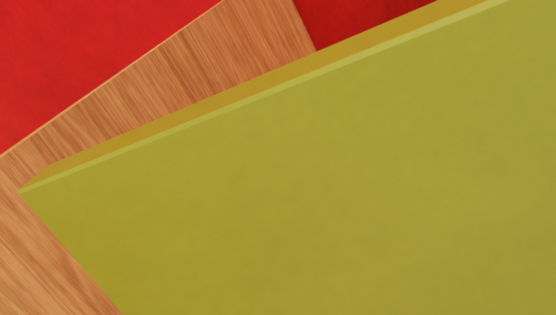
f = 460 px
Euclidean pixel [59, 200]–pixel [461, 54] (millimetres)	214
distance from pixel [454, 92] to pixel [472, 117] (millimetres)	12
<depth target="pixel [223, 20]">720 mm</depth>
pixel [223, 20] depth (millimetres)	720
